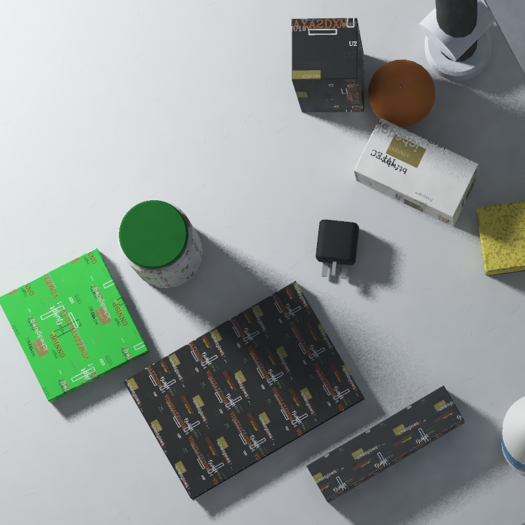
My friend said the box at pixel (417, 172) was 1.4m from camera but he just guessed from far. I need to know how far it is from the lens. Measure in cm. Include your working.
Actual span: about 12.6 cm
Opposite edges: (365, 147), (468, 196)
Span in pixels = sqrt((468 - 365)^2 + (196 - 147)^2) = 114 px
Focal length: about 3110 px
Depth = focal length * actual span / span in pixels = 3110 * 12.6 / 114 = 343.7 cm
